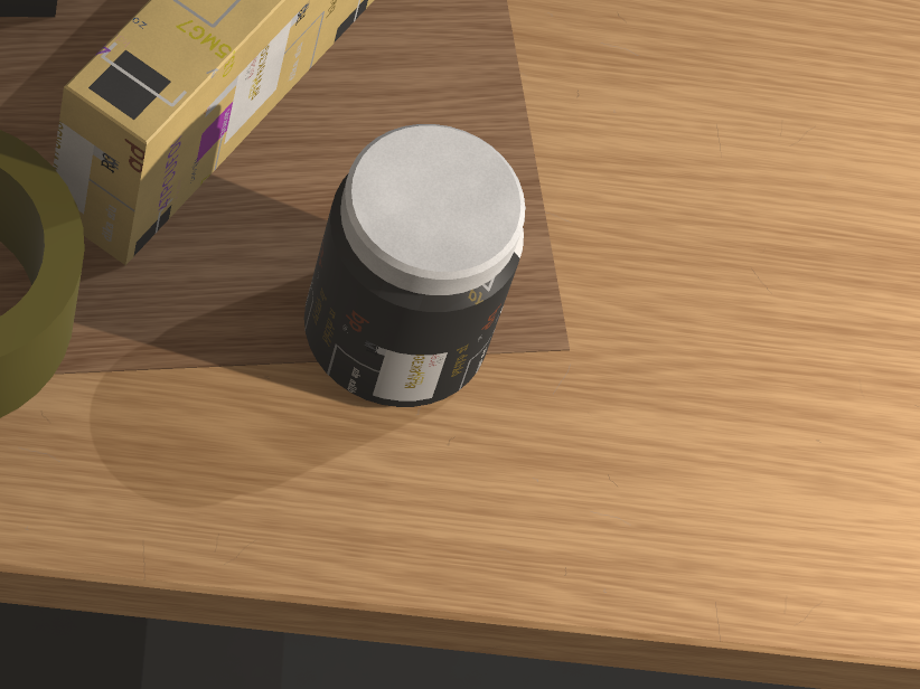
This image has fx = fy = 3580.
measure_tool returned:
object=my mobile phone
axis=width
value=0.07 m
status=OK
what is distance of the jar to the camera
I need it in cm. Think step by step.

Real size ≈ 6.8 cm
Endpoints: (324, 237), (507, 293)
Size in pixels = √((507 - 324)² + (293 - 237)²) = 191 px
Depth = focal length · real size / size in pixels = 3580 · 6.8 / 191 = 127.5 cm
